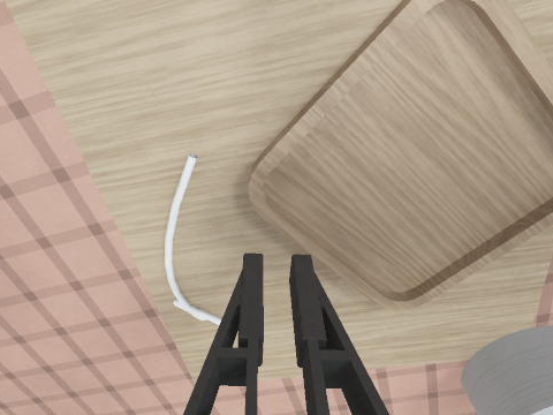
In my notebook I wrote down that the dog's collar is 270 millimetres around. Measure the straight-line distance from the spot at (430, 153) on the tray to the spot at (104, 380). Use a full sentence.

Going straight from the spot at (430, 153) on the tray to the spot at (104, 380) covers 296 millimetres.

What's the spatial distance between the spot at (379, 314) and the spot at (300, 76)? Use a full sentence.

Between the spot at (379, 314) and the spot at (300, 76), the distance is 166 millimetres.

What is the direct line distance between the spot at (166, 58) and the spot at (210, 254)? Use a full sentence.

The 3D distance between the spot at (166, 58) and the spot at (210, 254) comes to 112 millimetres.

